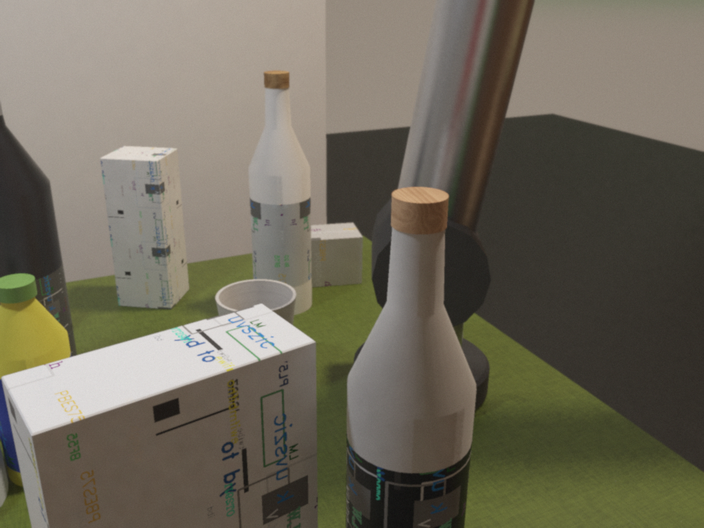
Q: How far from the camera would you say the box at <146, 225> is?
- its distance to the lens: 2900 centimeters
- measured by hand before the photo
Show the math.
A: 2900 centimeters can't be right, so I'll go by the picture.
True span ≈ 9.3 cm
Opposite edges: (109, 231), (183, 224)
Apparent span = √((183 − 109)² + (231 − 224)²) = 74 px
Focal length ≈ 710 px
Depth = focal length × true span ÷ apparent span = 710 × 9.3 ÷ 74 = 89.2 cm
